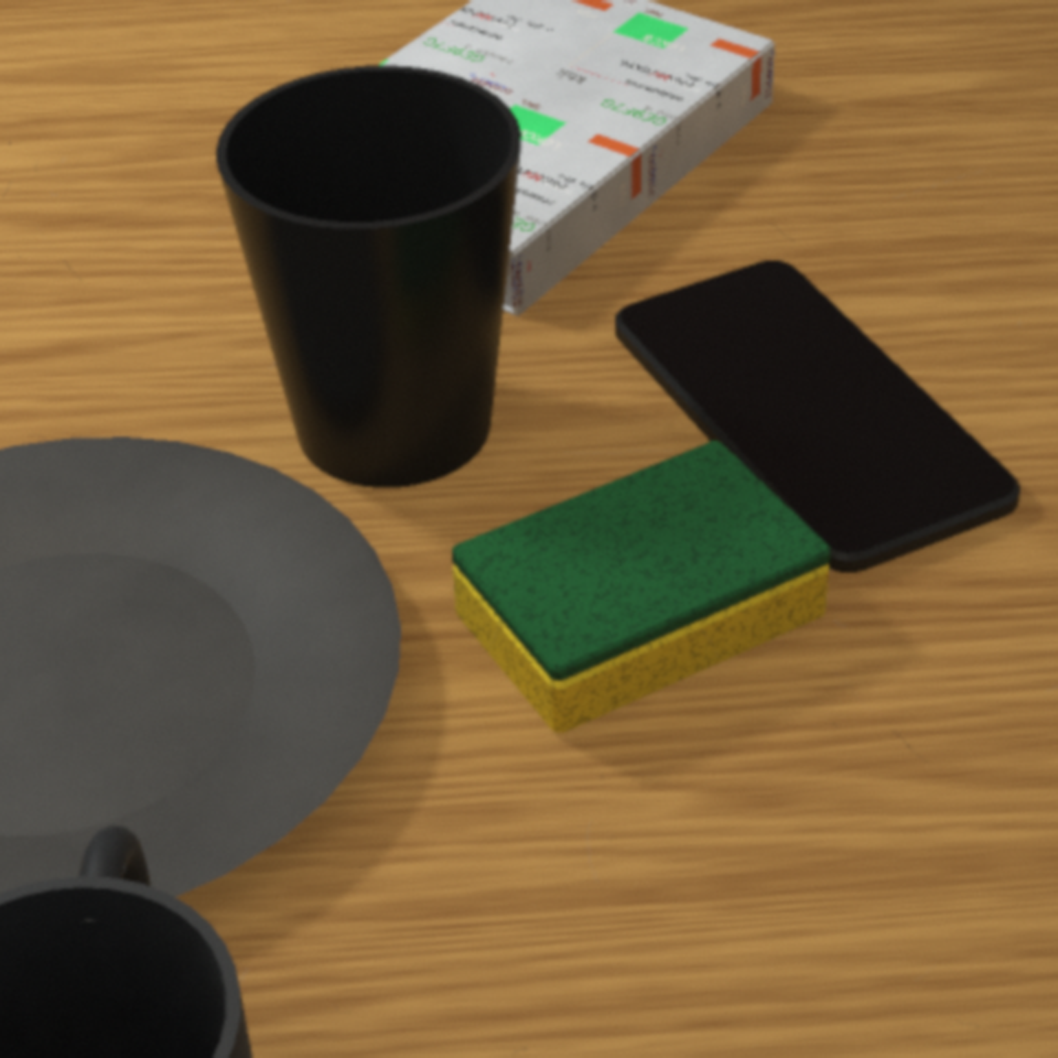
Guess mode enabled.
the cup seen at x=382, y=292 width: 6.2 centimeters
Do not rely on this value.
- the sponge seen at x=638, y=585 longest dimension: 9.9 centimeters
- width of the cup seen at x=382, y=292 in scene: 7.8 centimeters
